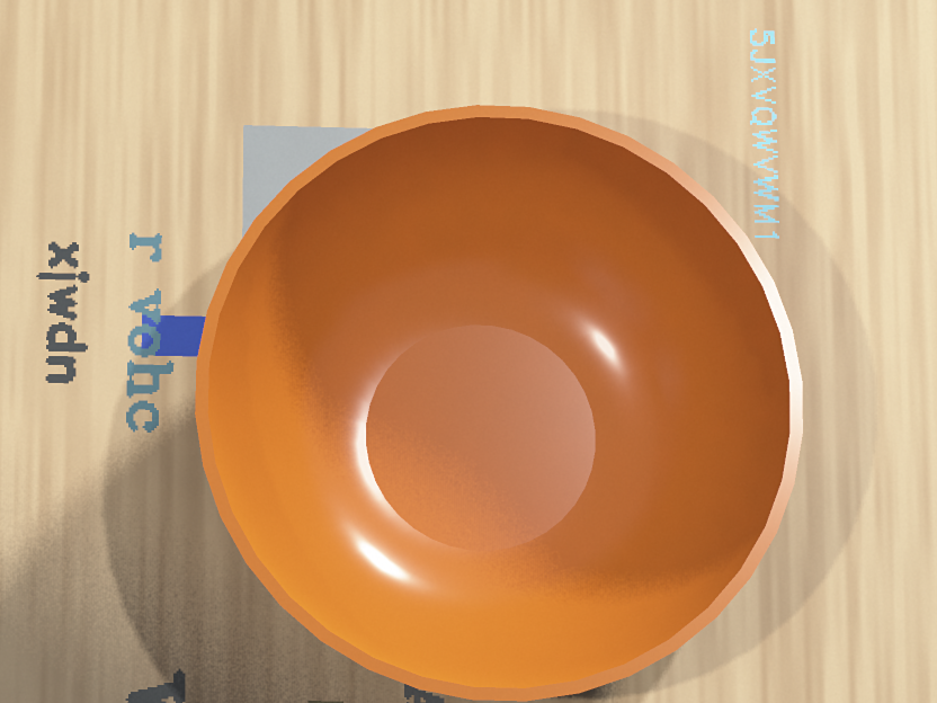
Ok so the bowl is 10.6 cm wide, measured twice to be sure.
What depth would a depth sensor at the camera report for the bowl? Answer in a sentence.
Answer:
Measured from the camera, the bowl is 59.5 cm away.
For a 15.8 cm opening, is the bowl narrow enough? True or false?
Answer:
True.
